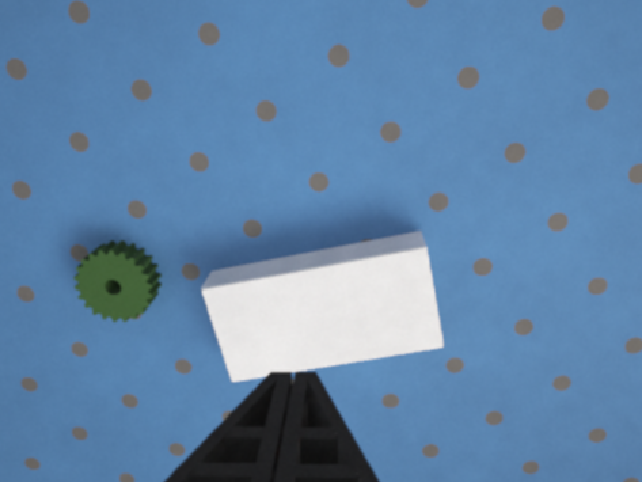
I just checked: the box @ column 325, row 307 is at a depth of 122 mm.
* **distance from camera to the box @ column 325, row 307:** 122 mm
